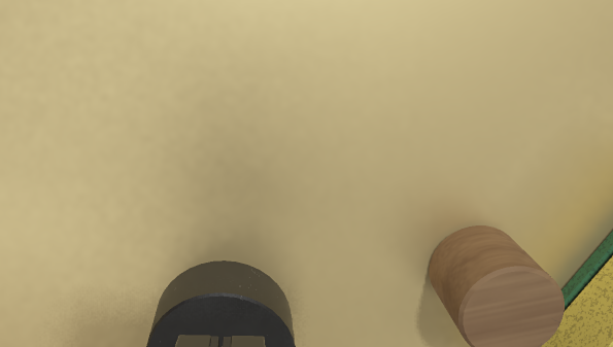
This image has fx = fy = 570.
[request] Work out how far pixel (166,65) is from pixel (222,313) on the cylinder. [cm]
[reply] 7.5
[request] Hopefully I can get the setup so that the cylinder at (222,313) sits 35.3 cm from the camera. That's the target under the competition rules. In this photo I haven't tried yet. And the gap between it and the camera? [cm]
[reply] 16.7
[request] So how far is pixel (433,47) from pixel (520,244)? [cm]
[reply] 7.3
